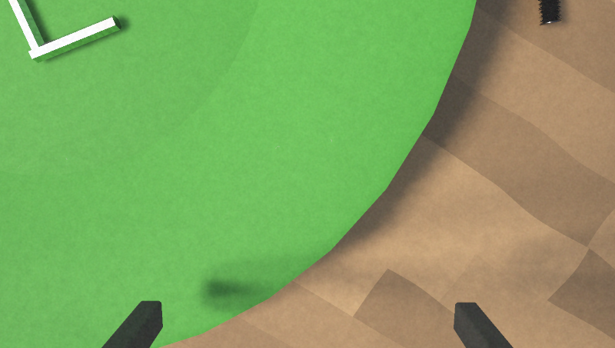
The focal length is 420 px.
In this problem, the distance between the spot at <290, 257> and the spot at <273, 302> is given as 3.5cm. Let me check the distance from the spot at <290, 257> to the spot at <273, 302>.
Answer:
3.5cm
